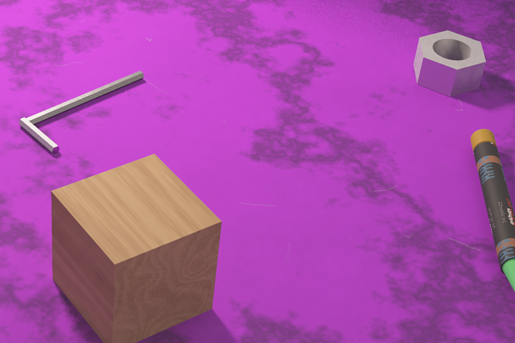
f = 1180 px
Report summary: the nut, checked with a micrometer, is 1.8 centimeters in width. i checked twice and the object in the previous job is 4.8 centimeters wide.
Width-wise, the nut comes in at 1.8 centimeters.
